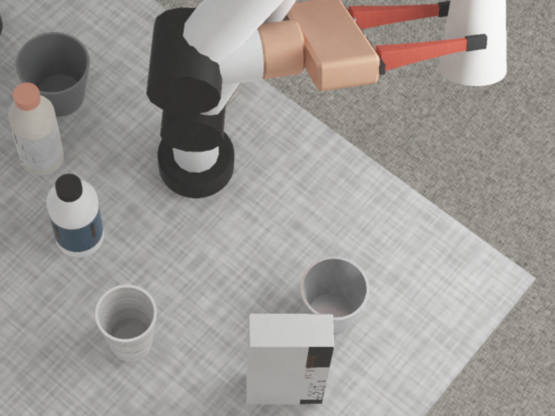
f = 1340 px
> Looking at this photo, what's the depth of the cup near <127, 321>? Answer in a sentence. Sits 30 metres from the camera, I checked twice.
Roughly 1.57 metres. The 30 metres figure must have the wrong number or unit.
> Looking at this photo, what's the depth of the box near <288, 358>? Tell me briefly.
Around 1.4 metres.
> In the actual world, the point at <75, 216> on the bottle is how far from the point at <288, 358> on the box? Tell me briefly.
Around 0.31 metres.
